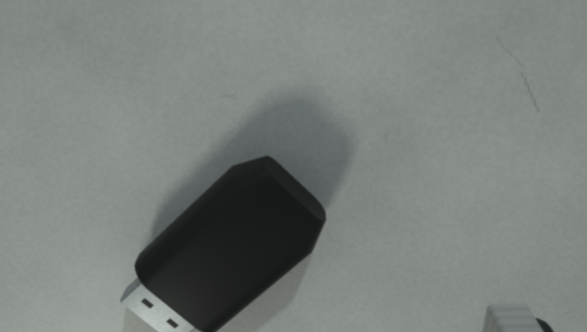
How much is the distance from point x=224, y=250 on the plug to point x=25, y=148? Approx. 4.3 cm
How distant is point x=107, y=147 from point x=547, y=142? Approx. 8.1 cm
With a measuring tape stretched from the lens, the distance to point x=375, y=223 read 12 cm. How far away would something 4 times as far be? 48 cm
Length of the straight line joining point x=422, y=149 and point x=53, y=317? Approx. 8.8 cm
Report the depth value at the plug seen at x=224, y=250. Approx. 11 cm
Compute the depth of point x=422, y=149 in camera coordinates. Approx. 11.4 cm
